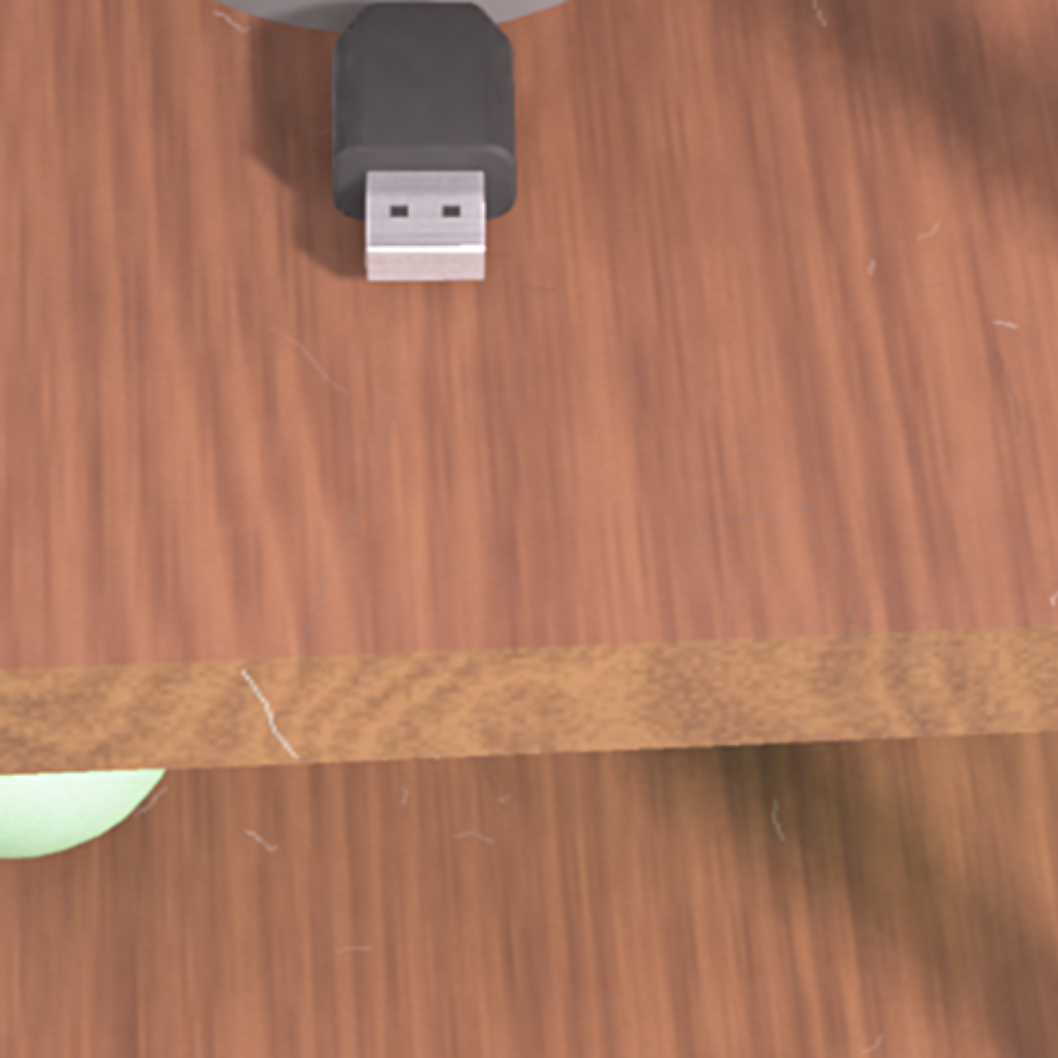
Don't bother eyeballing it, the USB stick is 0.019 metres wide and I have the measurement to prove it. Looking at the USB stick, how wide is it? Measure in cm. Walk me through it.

Physical span = 1.9 cm, as given
So the width is 1.9 cm.
